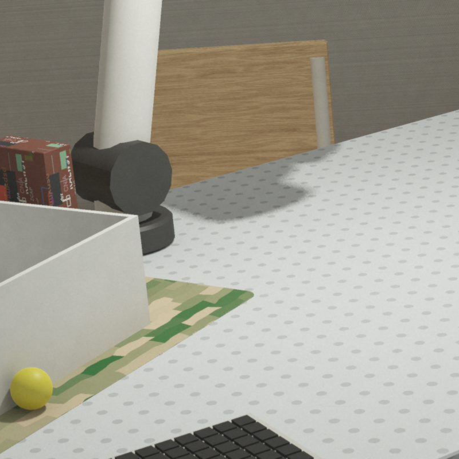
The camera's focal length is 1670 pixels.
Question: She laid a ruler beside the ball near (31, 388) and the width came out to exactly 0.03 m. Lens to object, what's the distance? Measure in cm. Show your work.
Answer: Actual size ≈ 3.0 cm (from the question)
Edge pixels: (10, 388), (52, 388)
Size in pixels = 52 - 10 = 42 px
Depth = focal length × actual size / size in pixels = 1670 × 3.0 / 42 = 119.3 cm
